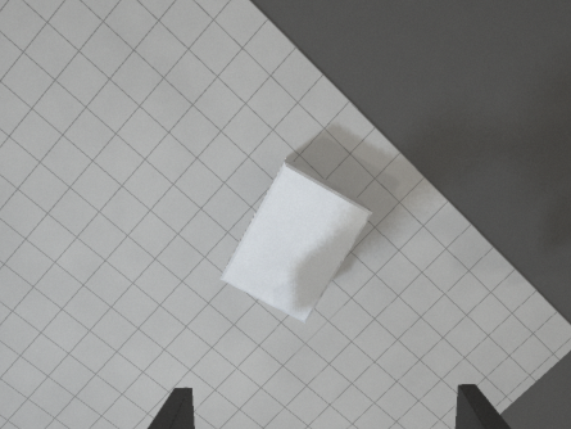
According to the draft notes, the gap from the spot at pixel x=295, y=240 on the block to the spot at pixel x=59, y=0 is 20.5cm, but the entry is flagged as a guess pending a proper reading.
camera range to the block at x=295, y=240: 22cm
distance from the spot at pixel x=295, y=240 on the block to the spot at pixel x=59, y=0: 16.1cm
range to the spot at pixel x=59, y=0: 24.4cm
